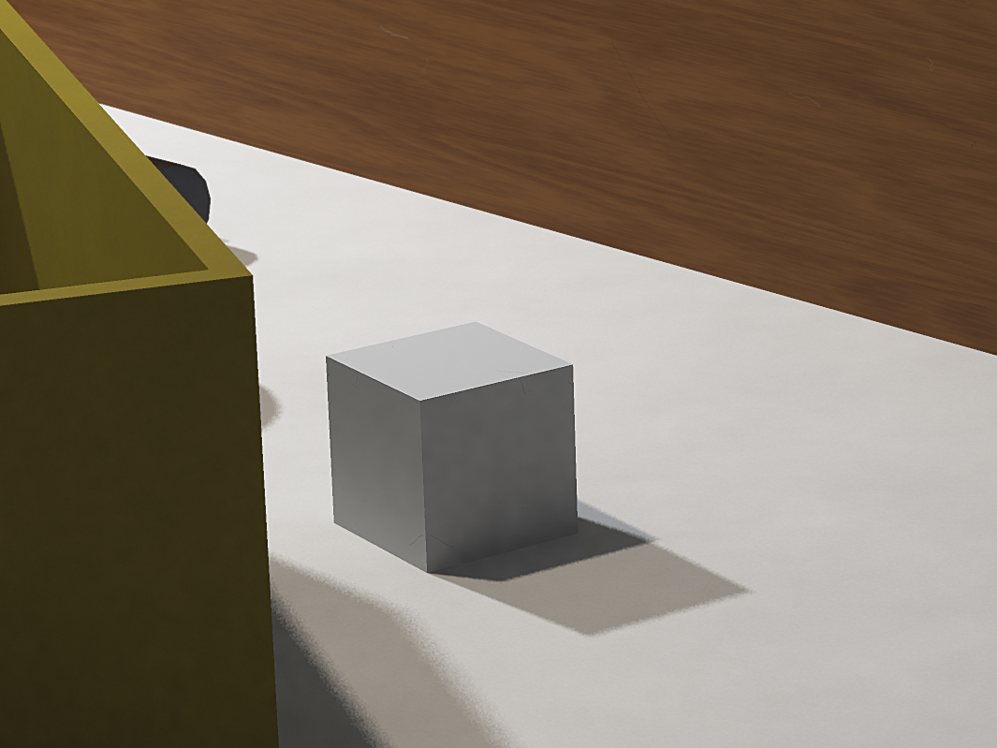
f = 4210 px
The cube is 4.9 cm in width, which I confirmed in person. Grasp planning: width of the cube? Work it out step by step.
True span = 4.9 cm (your figure)
No estimate is needed, so the answer is 4.9 cm.
